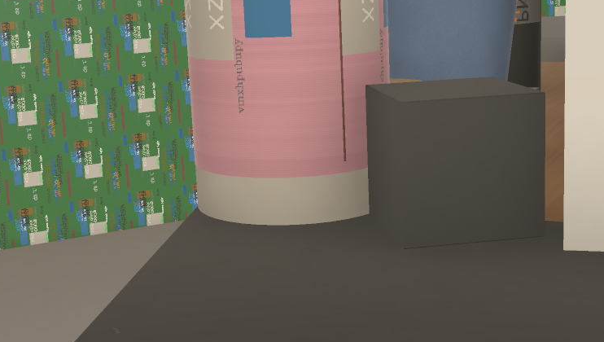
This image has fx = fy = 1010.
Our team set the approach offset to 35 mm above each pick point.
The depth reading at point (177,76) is 3979 mm.
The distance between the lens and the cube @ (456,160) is 278 mm.
